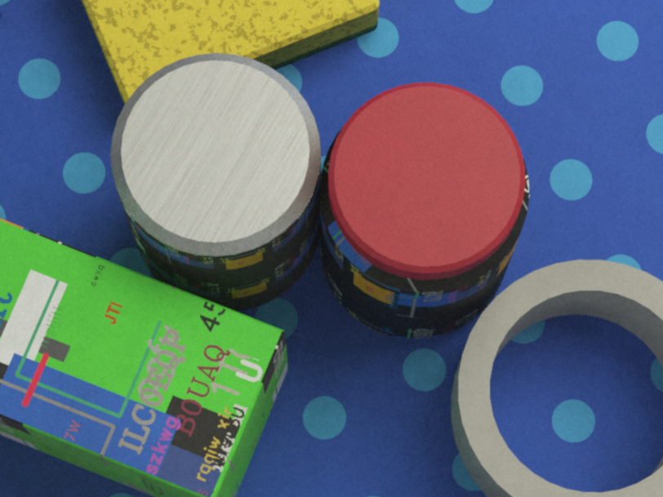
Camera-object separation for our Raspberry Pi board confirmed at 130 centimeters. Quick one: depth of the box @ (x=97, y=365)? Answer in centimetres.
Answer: around 79.4 centimeters
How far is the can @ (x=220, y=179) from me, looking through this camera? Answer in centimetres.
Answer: around 78 centimeters
